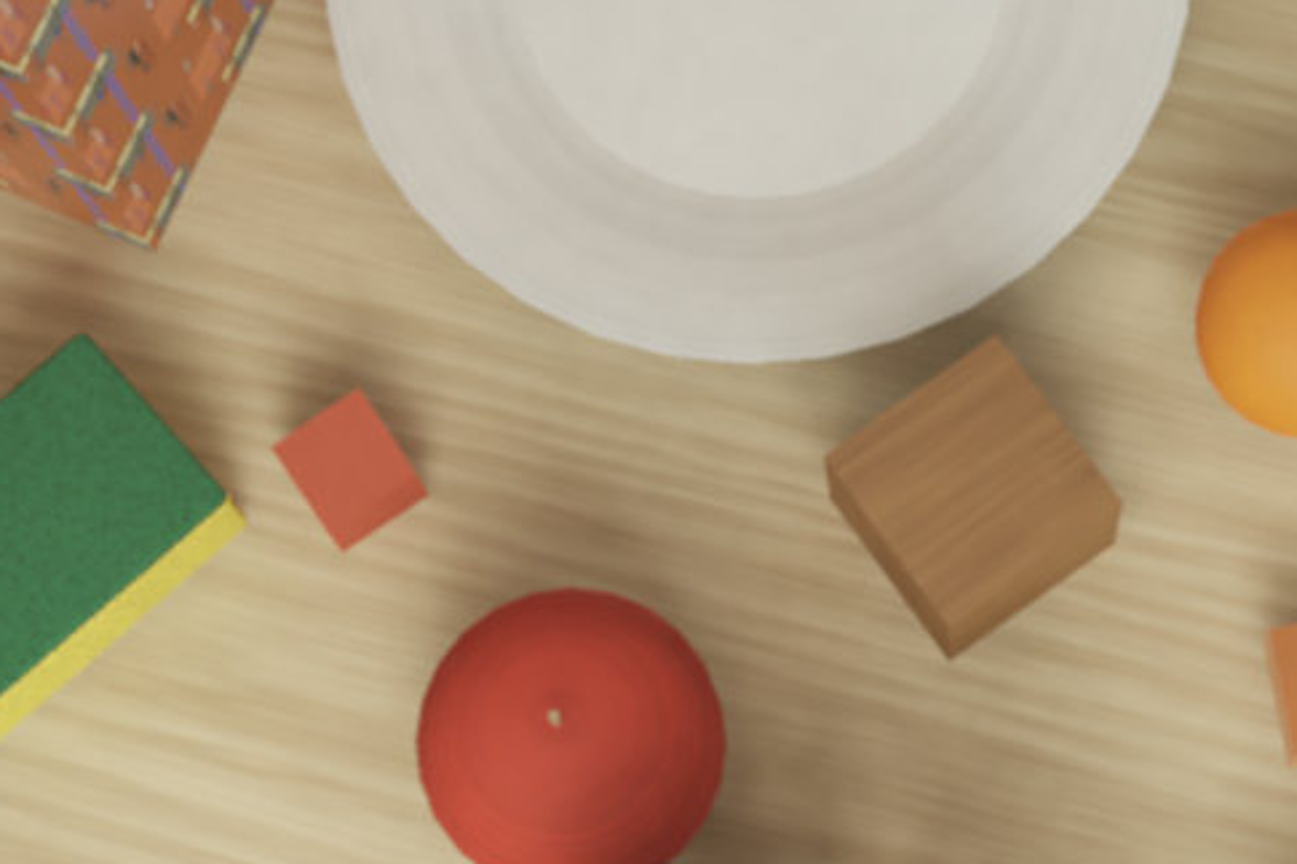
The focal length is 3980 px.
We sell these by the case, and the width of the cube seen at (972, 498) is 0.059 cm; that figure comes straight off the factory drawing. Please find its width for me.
About 0.059 m, going by the photo. Is 0.059 cm a typo?
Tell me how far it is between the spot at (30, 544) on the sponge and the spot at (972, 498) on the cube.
0.247 m
